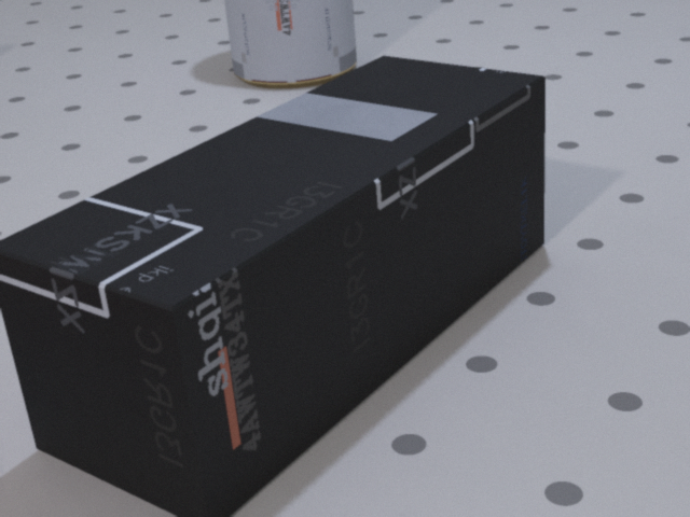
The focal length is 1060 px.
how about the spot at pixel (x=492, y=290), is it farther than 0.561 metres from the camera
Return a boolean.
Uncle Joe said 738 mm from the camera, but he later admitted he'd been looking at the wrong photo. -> False
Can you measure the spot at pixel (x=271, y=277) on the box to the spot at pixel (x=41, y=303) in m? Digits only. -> 0.061
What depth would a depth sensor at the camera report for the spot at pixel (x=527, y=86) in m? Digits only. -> 0.367
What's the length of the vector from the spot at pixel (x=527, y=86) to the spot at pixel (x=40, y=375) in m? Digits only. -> 0.189
